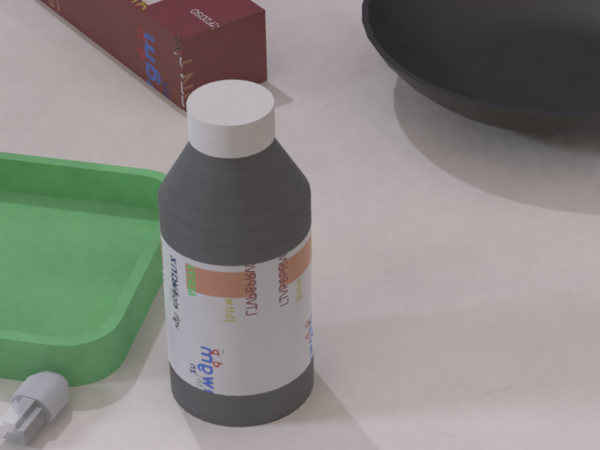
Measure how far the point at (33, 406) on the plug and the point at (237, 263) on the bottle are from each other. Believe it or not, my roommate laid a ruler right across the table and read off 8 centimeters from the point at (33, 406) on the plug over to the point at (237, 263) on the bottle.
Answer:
8 centimeters
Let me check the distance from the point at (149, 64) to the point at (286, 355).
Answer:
19.6 centimeters
